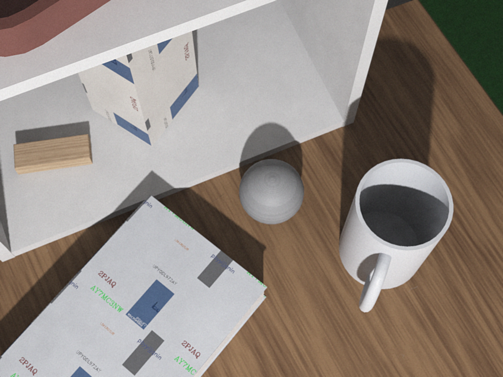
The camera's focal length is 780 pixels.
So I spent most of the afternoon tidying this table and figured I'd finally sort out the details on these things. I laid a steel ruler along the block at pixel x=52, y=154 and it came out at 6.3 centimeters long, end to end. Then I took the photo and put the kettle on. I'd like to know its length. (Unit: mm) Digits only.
63

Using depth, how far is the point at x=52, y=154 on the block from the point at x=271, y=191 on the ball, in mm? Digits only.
186

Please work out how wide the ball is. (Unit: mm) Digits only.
51

